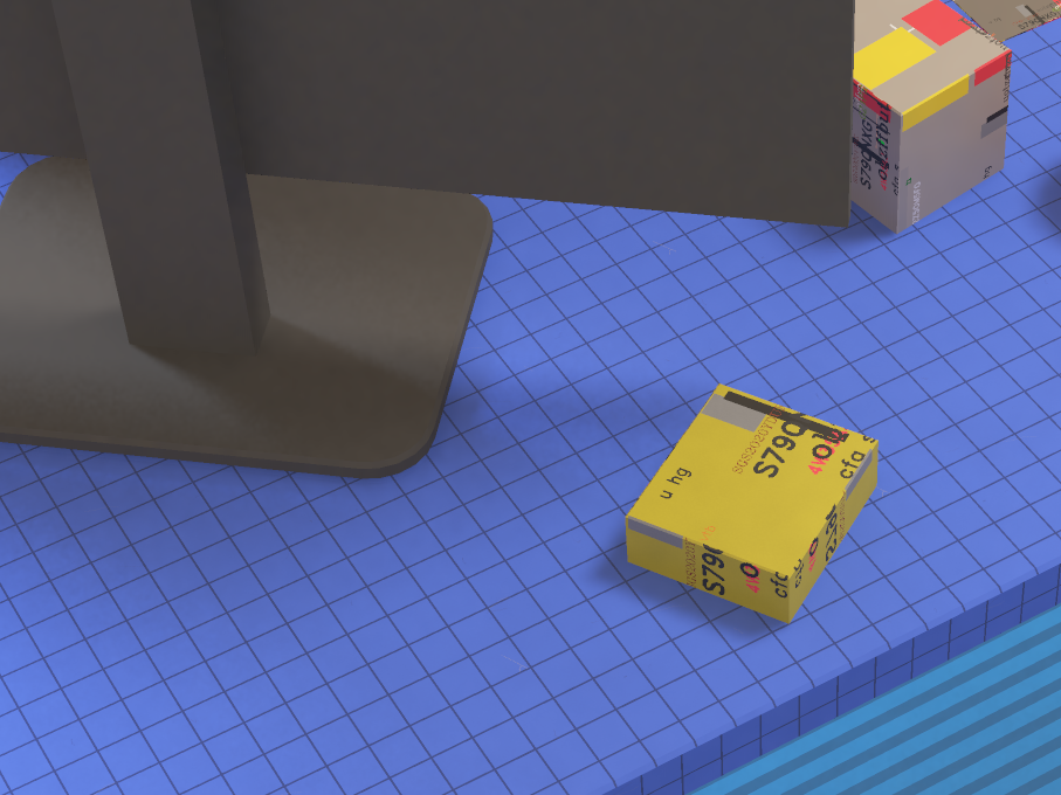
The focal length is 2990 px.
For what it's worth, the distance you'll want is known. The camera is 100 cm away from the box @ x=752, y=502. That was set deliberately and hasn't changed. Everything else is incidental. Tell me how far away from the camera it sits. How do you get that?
Distance from the camera ≈ 100.0 cm (from the question)
No estimate is needed, so the answer is 100.0 cm.
